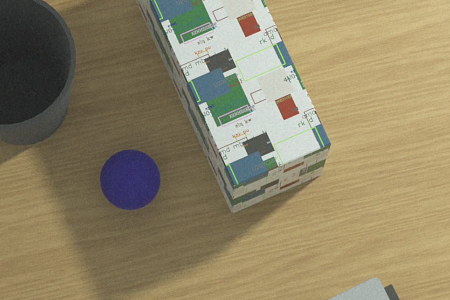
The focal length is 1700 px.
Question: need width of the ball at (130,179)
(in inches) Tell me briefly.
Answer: Just about 1.5 inches.

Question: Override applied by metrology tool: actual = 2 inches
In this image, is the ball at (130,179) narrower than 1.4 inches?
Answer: No

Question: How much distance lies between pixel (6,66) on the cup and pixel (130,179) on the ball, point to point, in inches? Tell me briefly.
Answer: 6.5 inches

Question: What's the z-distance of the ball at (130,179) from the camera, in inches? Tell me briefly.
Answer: 56.1 inches from the camera.

